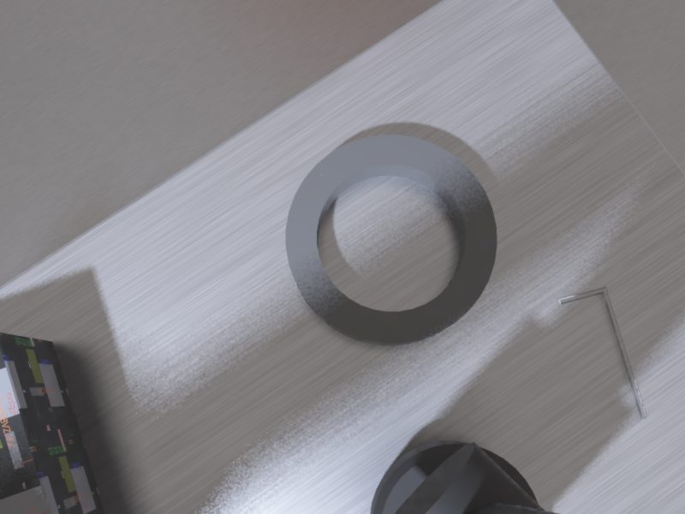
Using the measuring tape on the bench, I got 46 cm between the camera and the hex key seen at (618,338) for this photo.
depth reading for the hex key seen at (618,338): 46 cm
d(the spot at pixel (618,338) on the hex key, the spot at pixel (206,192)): 23.4 cm
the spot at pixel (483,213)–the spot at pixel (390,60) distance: 10.6 cm
